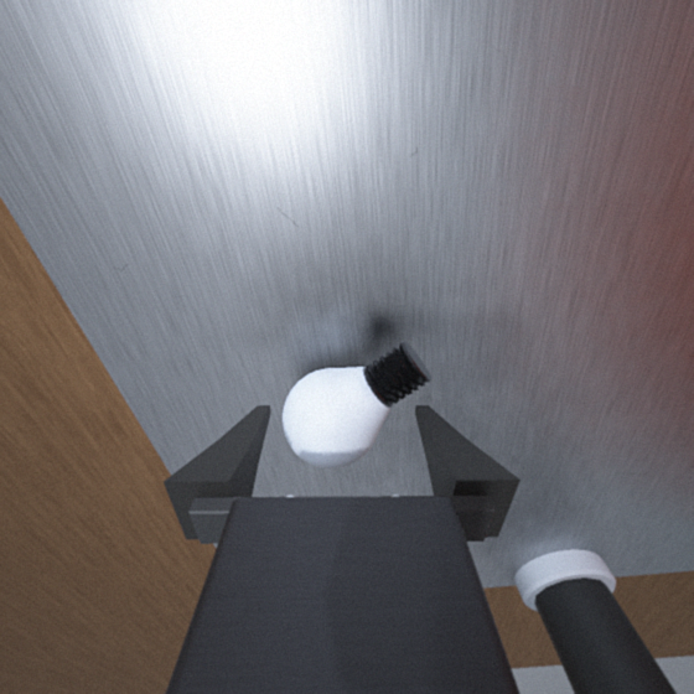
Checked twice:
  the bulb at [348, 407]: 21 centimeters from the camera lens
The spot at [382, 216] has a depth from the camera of 20.8 centimeters.
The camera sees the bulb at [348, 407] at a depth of 21 centimeters.
